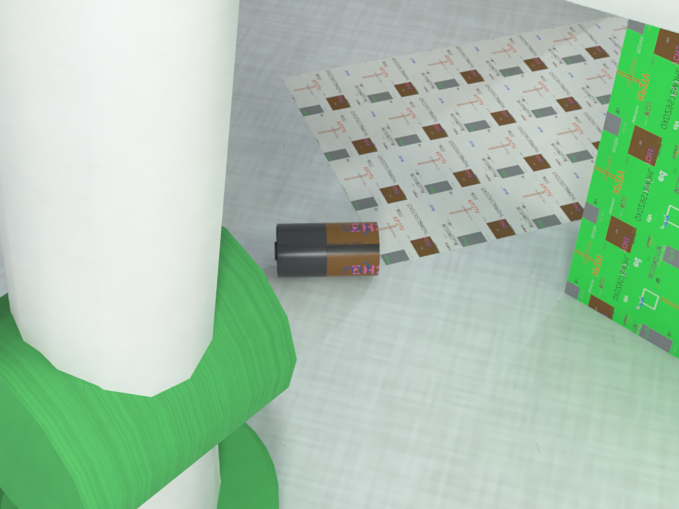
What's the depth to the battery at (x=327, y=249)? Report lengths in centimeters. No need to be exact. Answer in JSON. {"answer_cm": 68}
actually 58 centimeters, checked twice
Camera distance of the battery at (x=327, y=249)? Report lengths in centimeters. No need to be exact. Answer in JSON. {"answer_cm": 58}
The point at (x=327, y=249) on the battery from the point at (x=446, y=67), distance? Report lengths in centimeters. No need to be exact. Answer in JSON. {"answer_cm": 21}
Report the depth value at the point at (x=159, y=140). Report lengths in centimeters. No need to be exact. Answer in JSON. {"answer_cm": 29}
